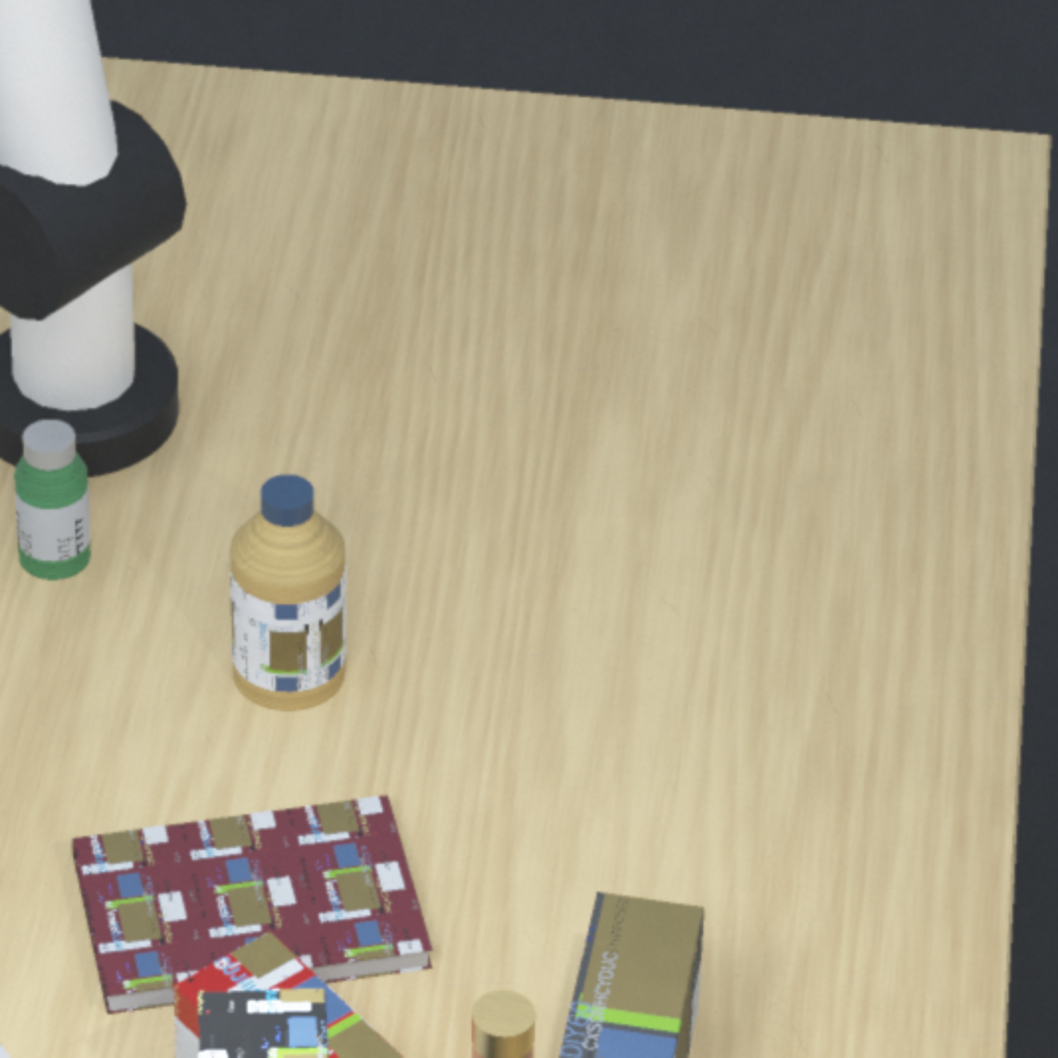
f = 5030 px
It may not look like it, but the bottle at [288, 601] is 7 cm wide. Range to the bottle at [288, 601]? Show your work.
Actual size = 7.0 cm, as given
Edge pixels: (232, 592), (343, 592)
Size in pixels = 343 - 232 = 111 px
Distance from the camera = focal length * actual size / size in pixels = 5030 * 7.0 / 111 = 317.2 cm
